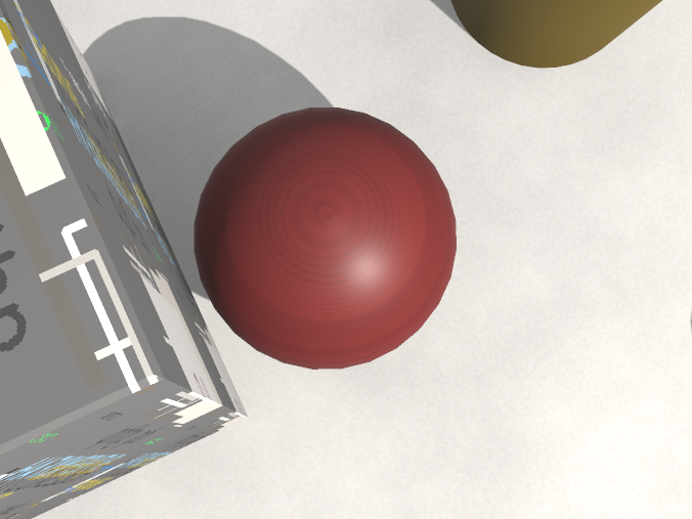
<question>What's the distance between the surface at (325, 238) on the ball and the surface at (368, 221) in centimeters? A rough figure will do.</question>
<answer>1 centimeter</answer>
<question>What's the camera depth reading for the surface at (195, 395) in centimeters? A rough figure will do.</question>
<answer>16 centimeters</answer>
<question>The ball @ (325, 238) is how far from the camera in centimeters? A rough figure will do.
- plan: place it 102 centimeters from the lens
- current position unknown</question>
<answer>24 centimeters</answer>
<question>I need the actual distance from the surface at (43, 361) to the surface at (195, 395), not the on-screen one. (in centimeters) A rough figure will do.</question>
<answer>4 centimeters</answer>
